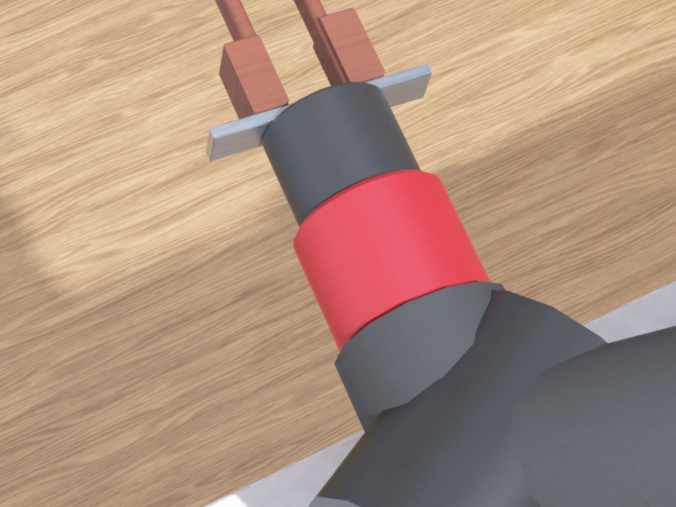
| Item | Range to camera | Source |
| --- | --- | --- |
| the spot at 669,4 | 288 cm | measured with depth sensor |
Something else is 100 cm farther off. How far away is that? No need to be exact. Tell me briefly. That would be 388 cm.
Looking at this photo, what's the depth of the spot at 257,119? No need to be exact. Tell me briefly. That's 117 cm.
